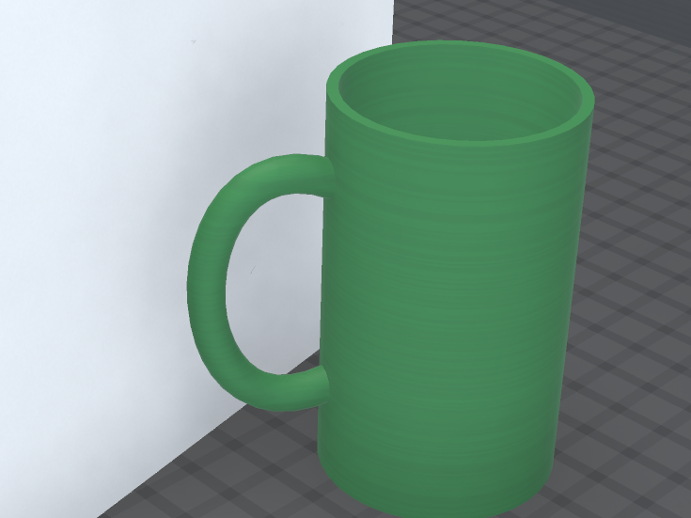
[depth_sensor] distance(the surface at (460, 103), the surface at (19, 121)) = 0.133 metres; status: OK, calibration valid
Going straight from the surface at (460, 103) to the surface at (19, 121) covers 0.133 metres.
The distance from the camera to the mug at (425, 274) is 0.385 metres.
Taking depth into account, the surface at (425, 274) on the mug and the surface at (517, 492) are 0.075 metres apart.
